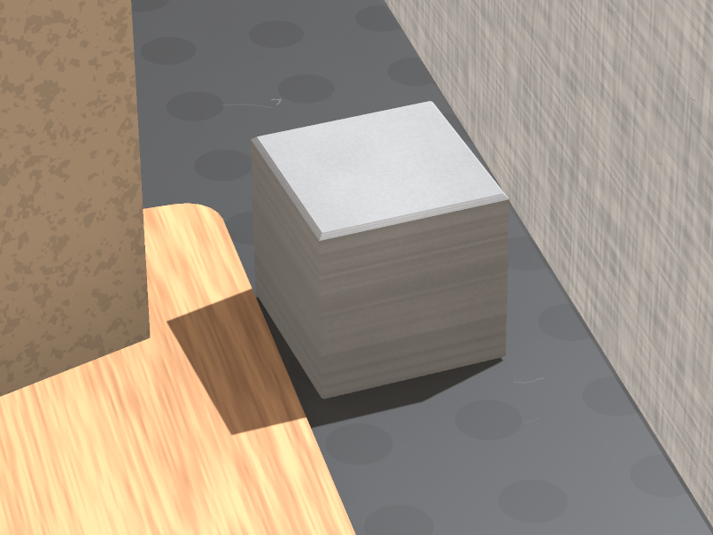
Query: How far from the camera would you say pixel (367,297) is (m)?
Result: 0.653 m
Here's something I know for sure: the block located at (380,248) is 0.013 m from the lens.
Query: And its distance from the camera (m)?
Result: That 0.013 m doesn't fit this picture. I'd estimate 0.647 m.
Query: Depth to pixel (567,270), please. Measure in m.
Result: 1.467 m
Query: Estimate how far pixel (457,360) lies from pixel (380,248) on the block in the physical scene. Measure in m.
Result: 0.04 m
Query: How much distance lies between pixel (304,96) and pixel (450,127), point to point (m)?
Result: 0.105 m
